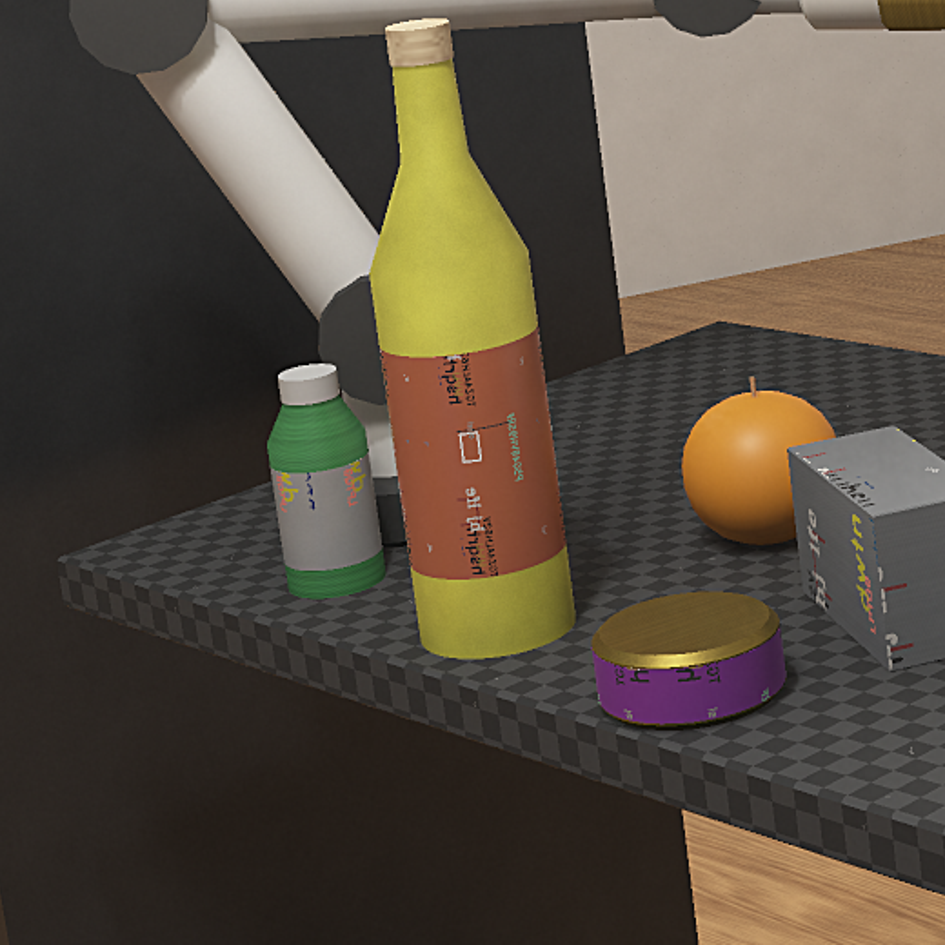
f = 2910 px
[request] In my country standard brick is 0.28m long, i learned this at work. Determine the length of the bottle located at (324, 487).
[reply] Estimated 0.12m.
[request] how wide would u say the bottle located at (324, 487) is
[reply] It measures about 0.05m.
